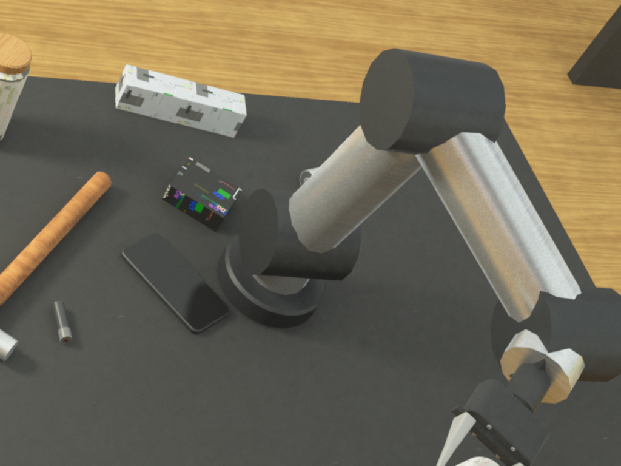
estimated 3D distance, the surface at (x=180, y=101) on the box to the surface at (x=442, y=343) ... 48 centimeters
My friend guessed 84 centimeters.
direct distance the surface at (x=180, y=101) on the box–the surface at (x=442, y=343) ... 48 centimeters
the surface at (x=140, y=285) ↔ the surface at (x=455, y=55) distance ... 201 centimeters
